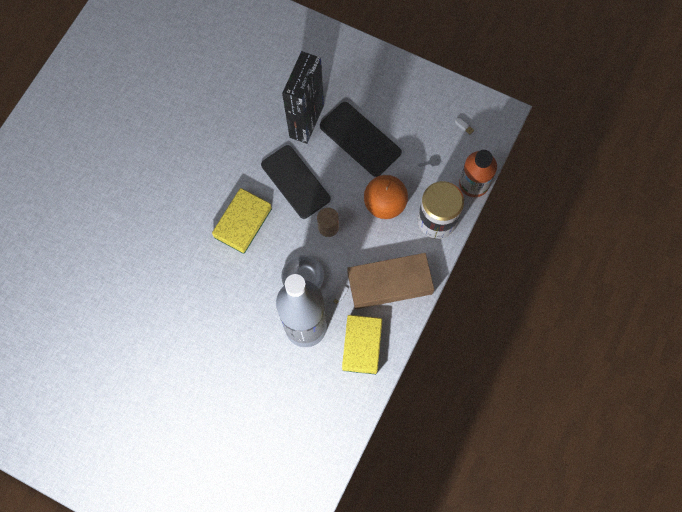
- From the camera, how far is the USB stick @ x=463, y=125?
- 5.2 ft from the camera.
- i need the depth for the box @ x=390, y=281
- I'd say 4.8 ft.
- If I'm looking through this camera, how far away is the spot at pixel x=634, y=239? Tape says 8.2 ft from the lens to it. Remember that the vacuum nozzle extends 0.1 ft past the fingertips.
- Based on your figure, 8.2 ft.
